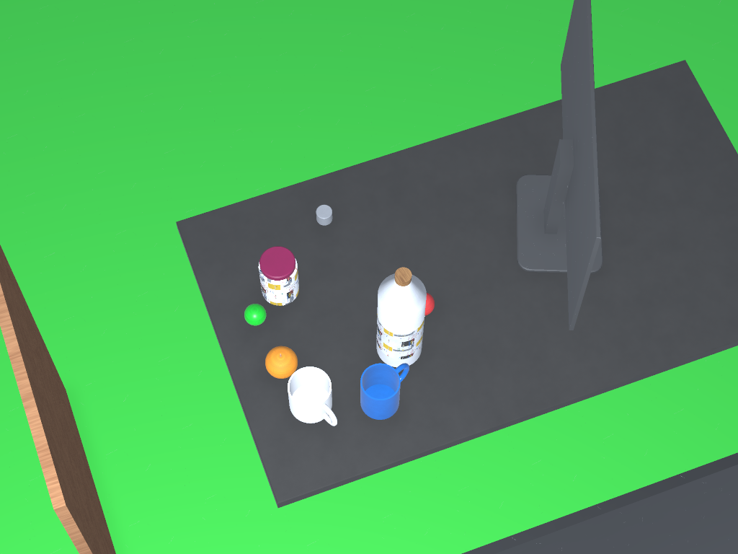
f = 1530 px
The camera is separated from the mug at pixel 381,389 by 2.92 meters.
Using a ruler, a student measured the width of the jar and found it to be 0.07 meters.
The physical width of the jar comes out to 0.07 meters.
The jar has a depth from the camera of 2.73 meters.
